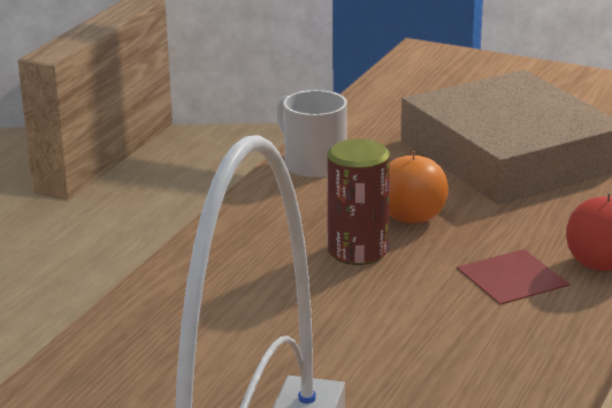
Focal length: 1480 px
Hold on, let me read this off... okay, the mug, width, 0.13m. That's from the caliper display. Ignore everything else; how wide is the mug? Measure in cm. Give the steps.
Real size ≈ 13.0 cm (your figure)
Answer: 13.0 cm
